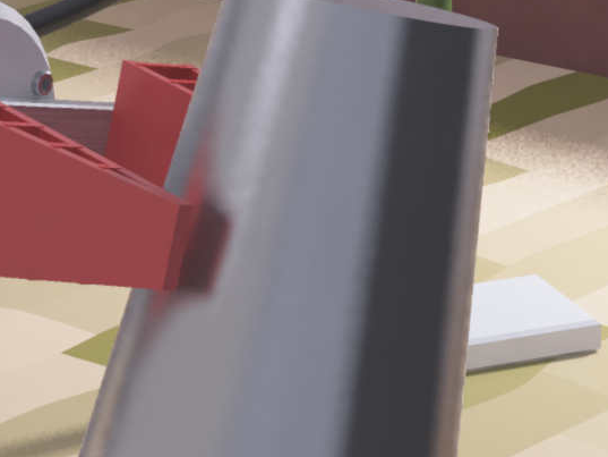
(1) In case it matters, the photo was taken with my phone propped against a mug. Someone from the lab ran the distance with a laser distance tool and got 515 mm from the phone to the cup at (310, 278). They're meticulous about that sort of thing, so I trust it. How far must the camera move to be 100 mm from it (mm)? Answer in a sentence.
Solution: That would be 415 mm.
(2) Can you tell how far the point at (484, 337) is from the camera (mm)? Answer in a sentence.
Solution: Seen from the camera, the point at (484, 337) lies at a depth of 1350 mm.
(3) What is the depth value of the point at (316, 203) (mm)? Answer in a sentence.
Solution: Along the camera's viewing axis, the point at (316, 203) is 515 mm out.
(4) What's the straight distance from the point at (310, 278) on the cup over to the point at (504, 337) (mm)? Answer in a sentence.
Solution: A string stretched from the point at (310, 278) on the cup to the point at (504, 337) would measure 842 mm.
